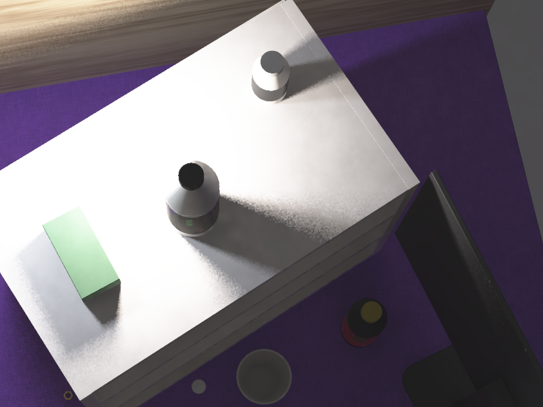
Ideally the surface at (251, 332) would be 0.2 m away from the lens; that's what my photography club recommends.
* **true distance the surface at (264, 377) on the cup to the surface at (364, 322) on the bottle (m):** 0.22
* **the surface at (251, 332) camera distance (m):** 2.17
